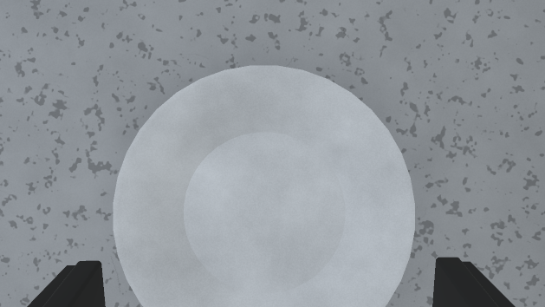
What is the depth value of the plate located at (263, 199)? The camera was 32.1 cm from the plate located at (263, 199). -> 32.1 cm
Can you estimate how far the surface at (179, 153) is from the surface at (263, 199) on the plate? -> 5.7 cm
